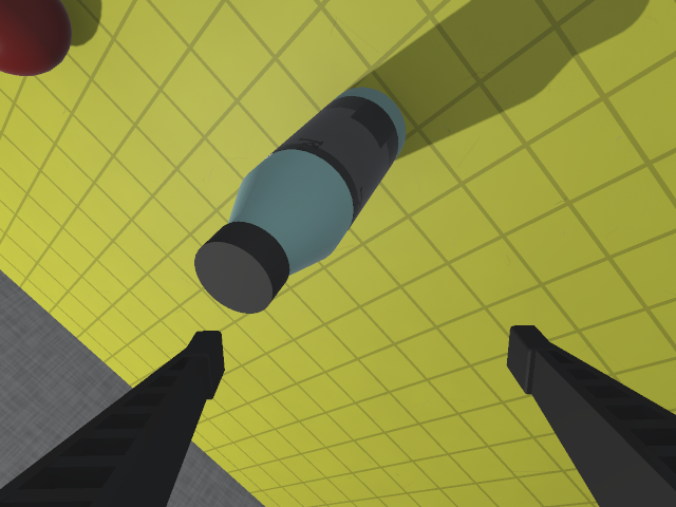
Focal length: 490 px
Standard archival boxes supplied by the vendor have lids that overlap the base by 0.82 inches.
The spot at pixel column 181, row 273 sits 15.8 inches from the camera.
